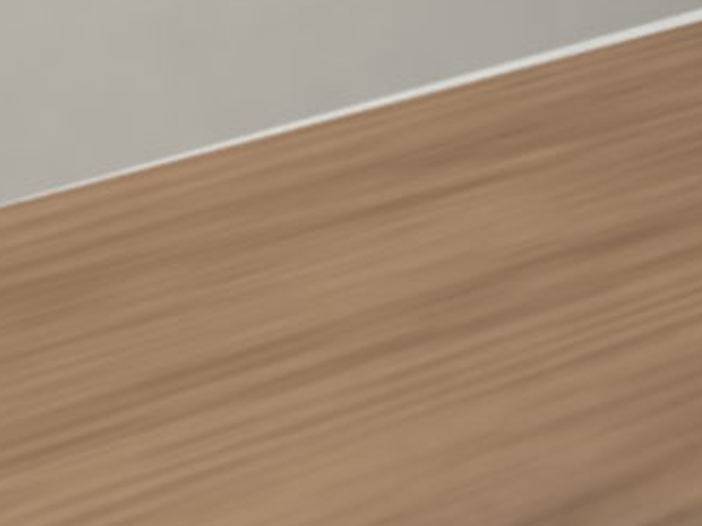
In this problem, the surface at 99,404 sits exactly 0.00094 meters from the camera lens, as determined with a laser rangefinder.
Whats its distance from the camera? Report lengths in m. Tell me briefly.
About 0.235 meters, going by the photo. Is 0.00094 meters a typo?

